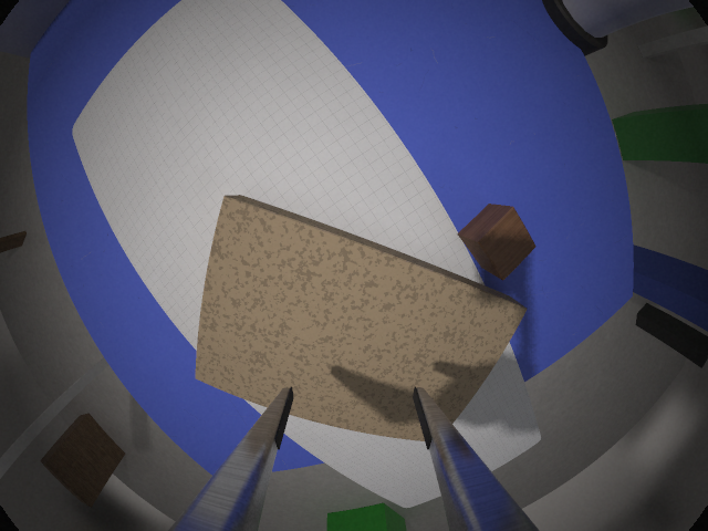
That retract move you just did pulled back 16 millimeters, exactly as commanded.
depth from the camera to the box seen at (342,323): 170 millimeters
